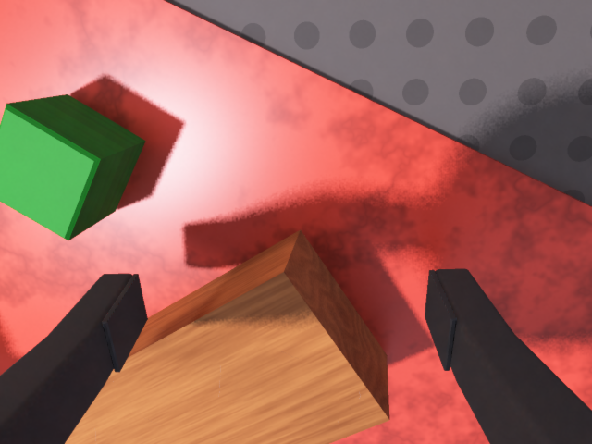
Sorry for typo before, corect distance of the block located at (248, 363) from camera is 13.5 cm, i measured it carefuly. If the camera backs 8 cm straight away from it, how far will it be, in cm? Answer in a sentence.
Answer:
Going by the figure you gave, it's 21.5 cm.
